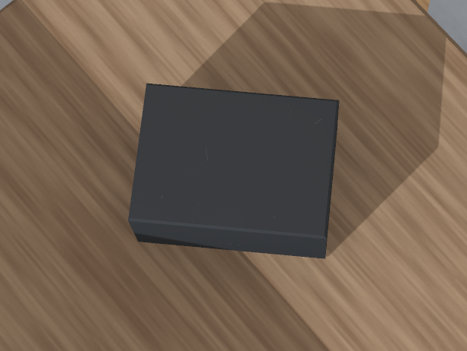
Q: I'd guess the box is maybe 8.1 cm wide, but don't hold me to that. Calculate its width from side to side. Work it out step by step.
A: Distance ≈ 44.7 cm
Edges: (135, 161), (332, 179)
Span in the image = √((332 - 135)² + (179 - 161)²) = 198 px
Focal length ≈ 1380 px
True span = distance × span in the image / focal length = 44.7 × 198 / 1380 = 6.4 cm
